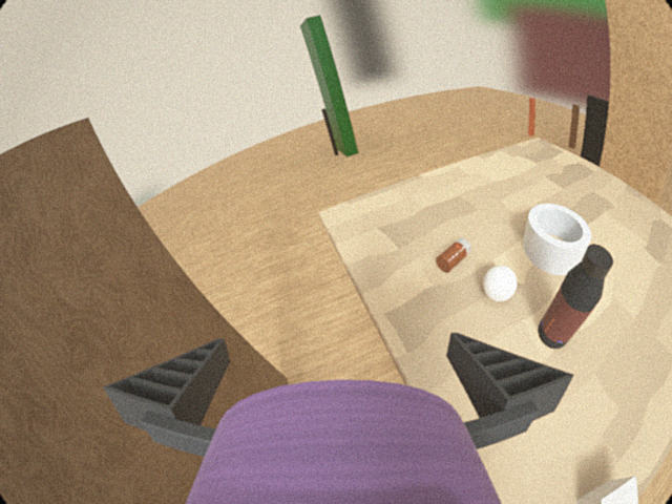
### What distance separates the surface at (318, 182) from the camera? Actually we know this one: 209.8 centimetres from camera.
209.8 centimetres

